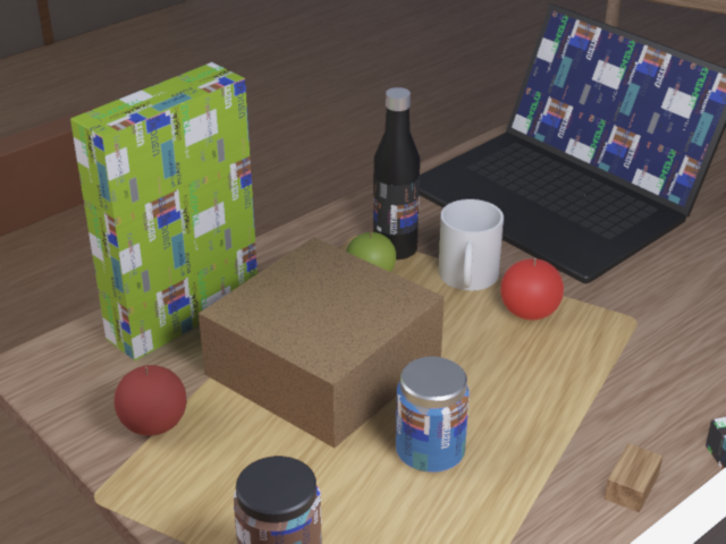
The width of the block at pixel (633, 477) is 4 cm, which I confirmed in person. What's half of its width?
It works out to 2 cm.
